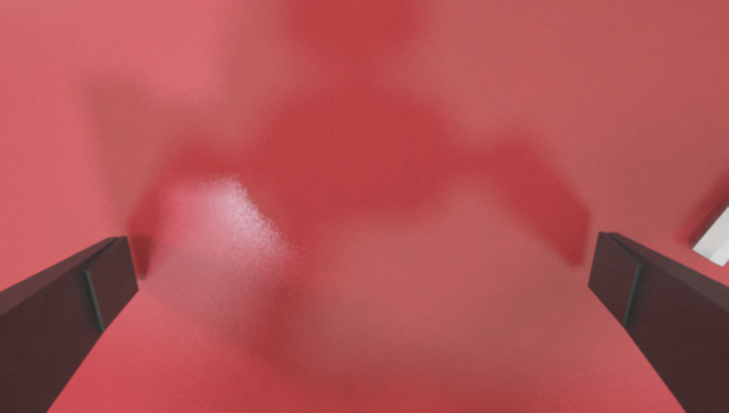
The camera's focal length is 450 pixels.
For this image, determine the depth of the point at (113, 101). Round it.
10 cm
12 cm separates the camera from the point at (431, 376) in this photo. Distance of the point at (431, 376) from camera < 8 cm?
No
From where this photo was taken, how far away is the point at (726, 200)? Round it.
10 cm
